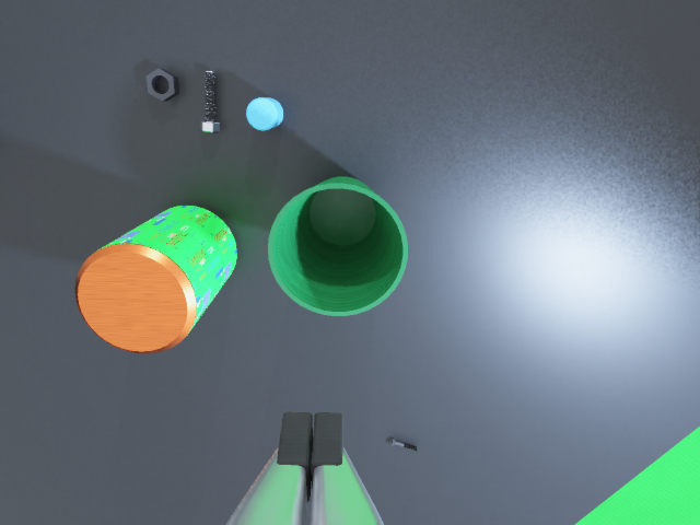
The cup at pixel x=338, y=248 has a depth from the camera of 368 mm.
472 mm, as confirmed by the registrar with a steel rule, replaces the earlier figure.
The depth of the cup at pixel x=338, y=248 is 472 mm.
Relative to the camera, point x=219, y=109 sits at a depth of 441 mm.
